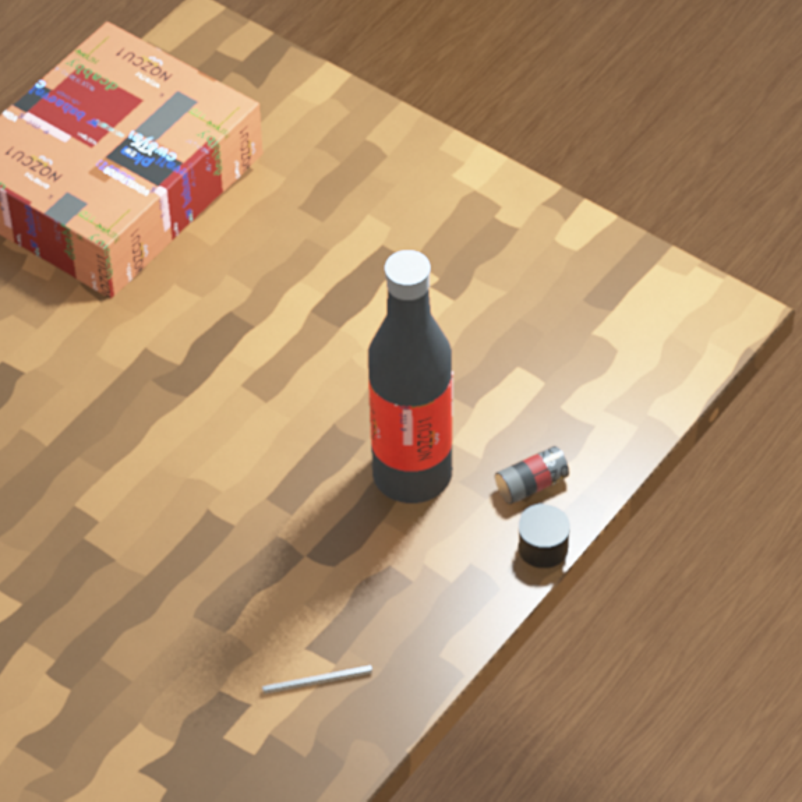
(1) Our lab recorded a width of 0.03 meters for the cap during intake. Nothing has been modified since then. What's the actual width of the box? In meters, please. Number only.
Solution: 0.16
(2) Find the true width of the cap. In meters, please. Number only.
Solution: 0.03
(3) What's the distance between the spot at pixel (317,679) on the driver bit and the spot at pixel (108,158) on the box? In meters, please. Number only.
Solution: 0.39
